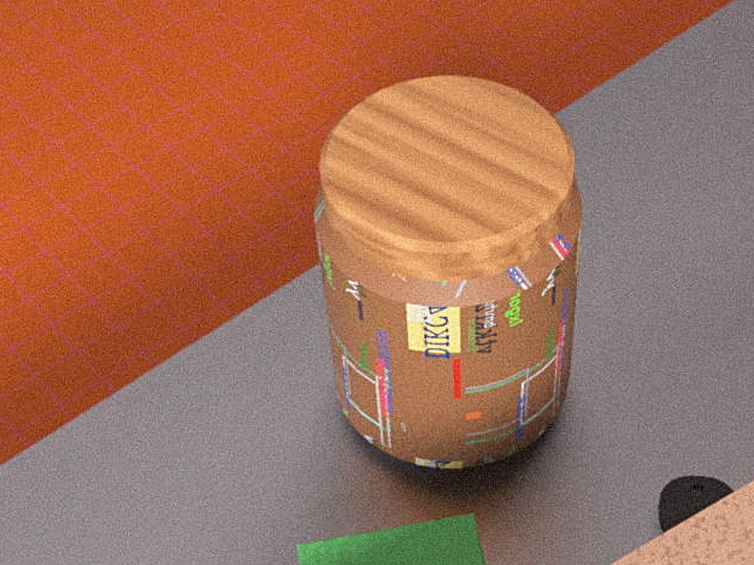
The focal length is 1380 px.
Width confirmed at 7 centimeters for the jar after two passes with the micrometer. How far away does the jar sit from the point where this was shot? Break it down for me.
Physical size = 7.0 cm (your figure)
Edges: (322, 271), (577, 271)
Apparent size = 577 - 322 = 255 px
Depth = focal length * physical size / apparent size = 1380 * 7.0 / 255 = 37.9 cm
